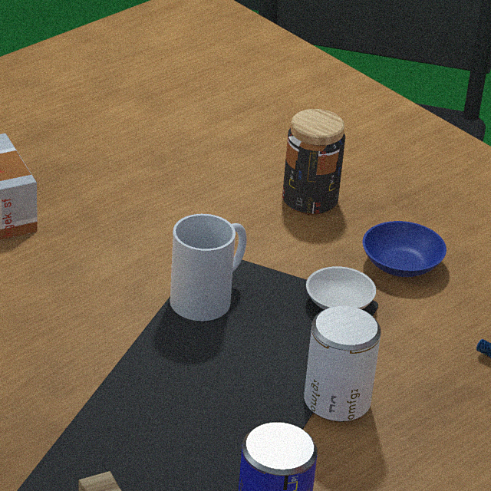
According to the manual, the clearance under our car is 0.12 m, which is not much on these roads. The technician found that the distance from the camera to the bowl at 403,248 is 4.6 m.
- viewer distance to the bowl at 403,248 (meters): 4.6
